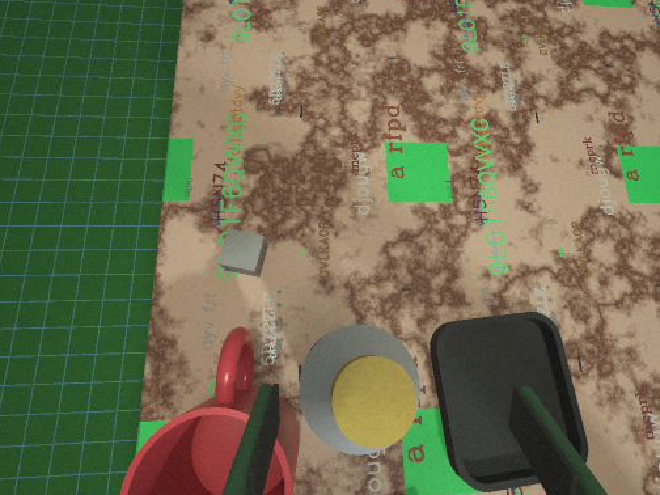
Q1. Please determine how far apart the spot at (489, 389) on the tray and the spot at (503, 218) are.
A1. 0.132 metres.

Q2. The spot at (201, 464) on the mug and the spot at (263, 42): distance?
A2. 0.327 metres.

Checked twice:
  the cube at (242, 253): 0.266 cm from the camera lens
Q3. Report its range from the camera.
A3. That 0.266 cm doesn't fit this picture. I'd estimate 0.266 metres.

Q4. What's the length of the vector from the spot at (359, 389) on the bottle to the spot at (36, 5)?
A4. 1.41 metres.

